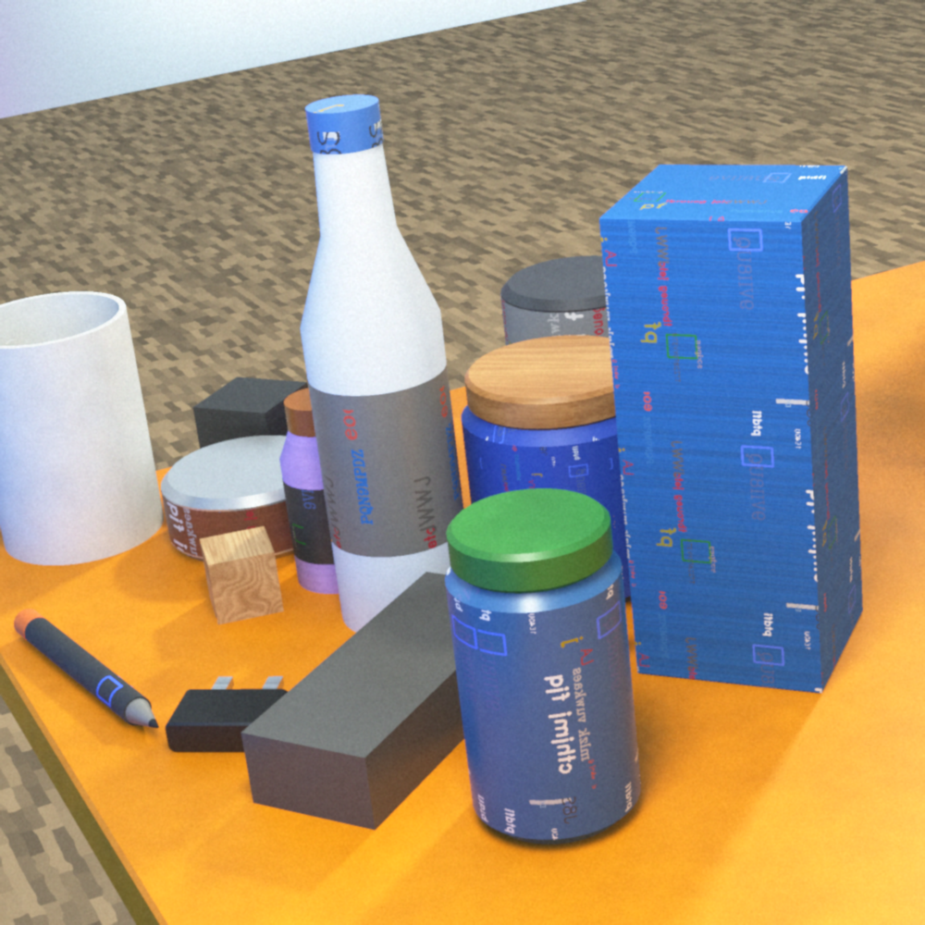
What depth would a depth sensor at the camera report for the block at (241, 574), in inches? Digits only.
36.2

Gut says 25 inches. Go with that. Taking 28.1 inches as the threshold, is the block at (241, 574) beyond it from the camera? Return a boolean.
True

